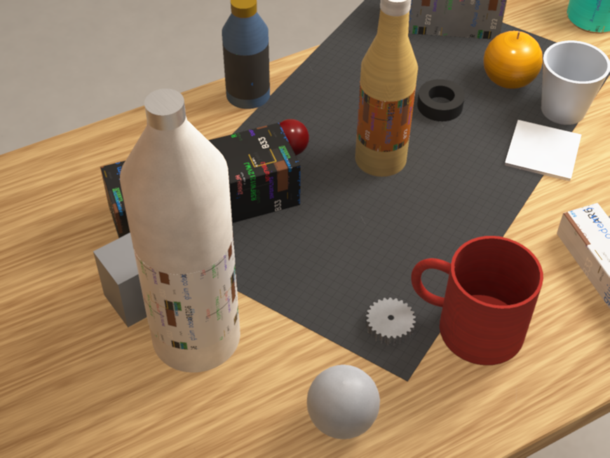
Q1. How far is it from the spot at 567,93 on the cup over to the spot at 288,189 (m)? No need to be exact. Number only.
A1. 0.35

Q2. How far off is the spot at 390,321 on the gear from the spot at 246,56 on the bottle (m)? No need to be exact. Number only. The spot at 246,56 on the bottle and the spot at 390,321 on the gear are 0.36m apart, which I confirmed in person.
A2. 0.36

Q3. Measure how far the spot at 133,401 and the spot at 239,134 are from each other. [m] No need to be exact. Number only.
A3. 0.31

